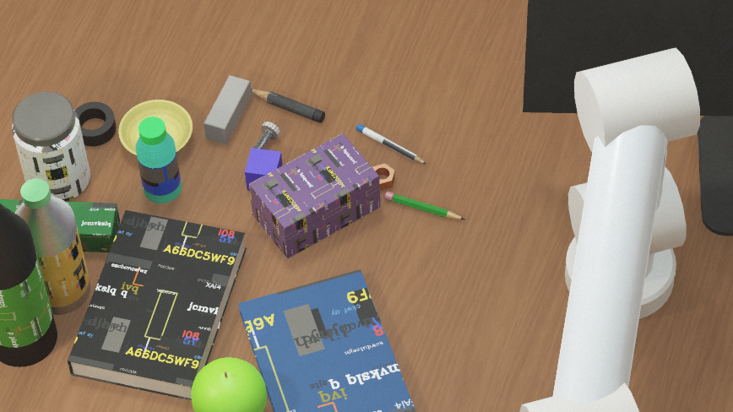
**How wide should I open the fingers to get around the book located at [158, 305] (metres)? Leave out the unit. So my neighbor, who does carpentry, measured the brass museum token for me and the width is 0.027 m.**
0.14

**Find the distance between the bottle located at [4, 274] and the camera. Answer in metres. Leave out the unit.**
2.22

